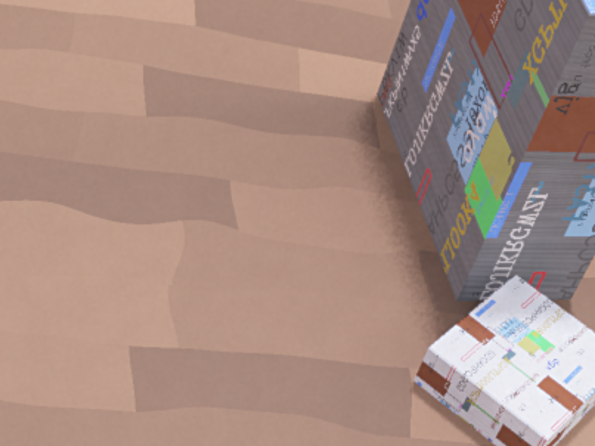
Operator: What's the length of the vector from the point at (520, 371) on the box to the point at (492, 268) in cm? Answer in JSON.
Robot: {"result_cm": 6.9}
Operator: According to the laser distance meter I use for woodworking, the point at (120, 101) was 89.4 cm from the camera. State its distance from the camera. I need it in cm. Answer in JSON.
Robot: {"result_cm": 89.4}
